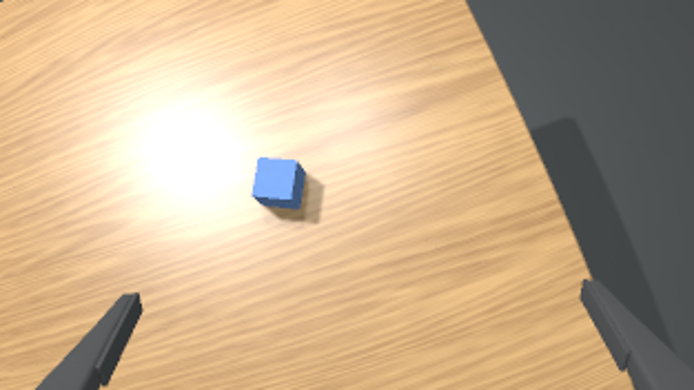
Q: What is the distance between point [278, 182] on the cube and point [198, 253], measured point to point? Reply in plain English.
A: approx 9.7 centimetres
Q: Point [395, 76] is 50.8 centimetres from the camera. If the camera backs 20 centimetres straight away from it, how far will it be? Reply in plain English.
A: Going by the figure you gave, it's 70.8 centimetres.
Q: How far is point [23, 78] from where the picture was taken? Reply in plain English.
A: It's 57.3 centimetres away.
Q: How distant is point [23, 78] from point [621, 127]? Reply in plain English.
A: It comes to 100.7 centimetres.
